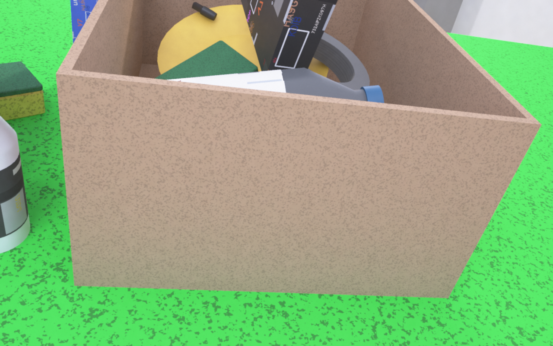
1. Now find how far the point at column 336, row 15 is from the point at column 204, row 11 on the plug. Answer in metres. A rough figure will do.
around 0.18m
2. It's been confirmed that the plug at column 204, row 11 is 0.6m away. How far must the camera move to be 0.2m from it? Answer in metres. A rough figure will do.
0.4m
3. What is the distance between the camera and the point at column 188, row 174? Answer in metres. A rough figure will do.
around 0.32m
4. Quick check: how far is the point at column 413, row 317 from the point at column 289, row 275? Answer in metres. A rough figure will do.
around 0.11m
